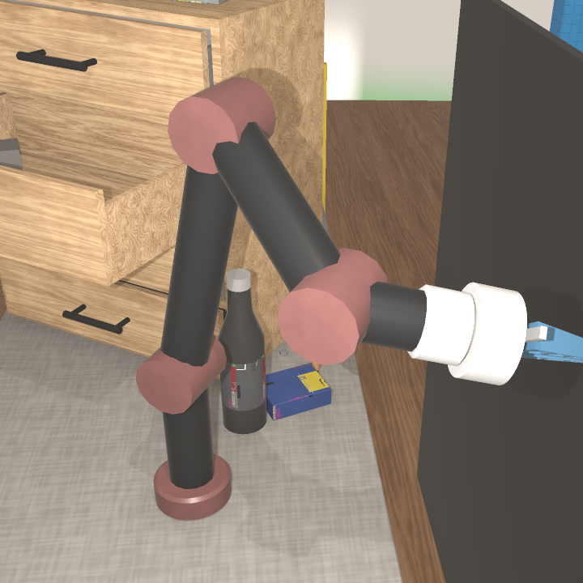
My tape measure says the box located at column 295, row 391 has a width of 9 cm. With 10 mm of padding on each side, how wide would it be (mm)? That comes to 110 mm.
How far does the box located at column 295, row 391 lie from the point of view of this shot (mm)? 1135 mm.
